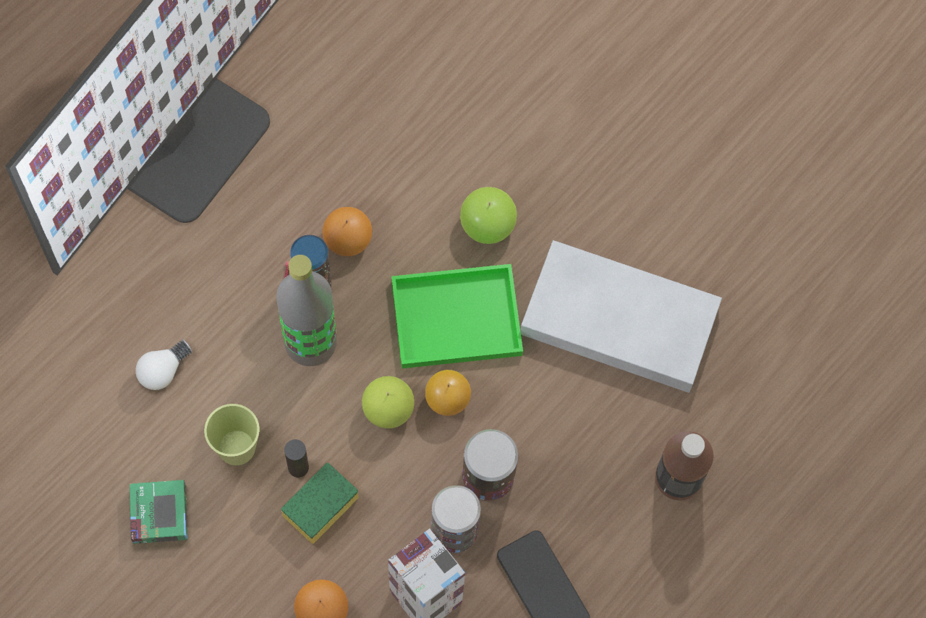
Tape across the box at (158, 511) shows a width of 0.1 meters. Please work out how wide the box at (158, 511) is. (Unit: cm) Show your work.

Physical size ≈ 10.0 cm (given)
So the width is 10.0 cm.
